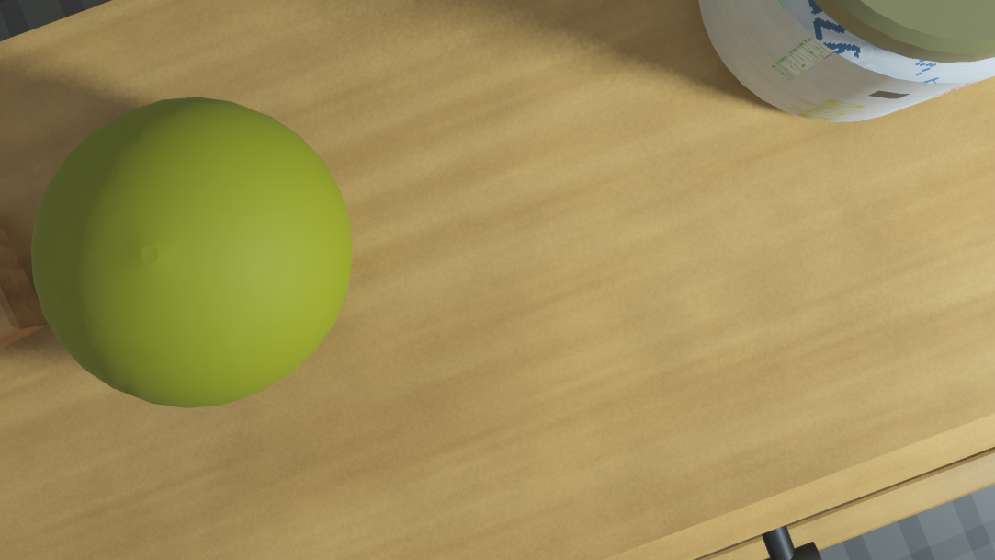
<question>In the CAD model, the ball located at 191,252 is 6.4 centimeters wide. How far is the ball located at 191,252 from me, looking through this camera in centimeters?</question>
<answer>26.3</answer>
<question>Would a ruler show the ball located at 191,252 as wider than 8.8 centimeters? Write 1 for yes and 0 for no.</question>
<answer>0</answer>
